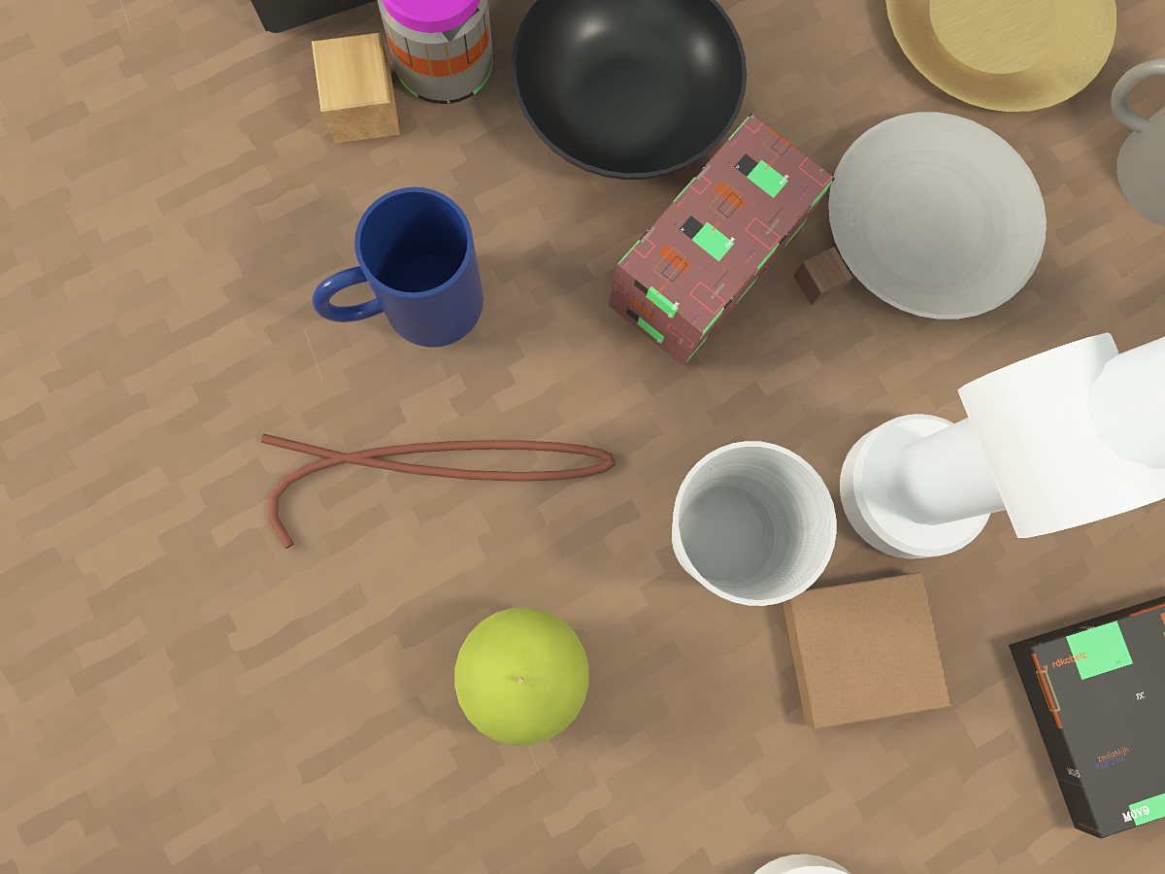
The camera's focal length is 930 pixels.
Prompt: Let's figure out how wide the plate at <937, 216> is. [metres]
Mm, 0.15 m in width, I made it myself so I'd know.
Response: 0.15 m.

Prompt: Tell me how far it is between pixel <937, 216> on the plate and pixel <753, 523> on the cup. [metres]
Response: 0.258 m.

